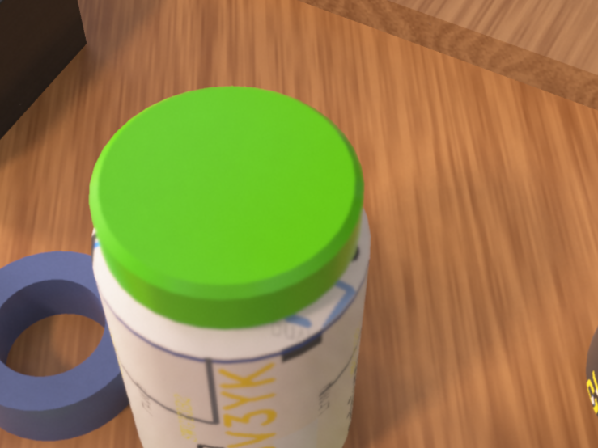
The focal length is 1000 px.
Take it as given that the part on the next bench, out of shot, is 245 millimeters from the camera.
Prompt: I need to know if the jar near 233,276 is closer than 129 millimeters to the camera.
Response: no

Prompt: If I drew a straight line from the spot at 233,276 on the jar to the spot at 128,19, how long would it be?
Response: about 225 millimeters

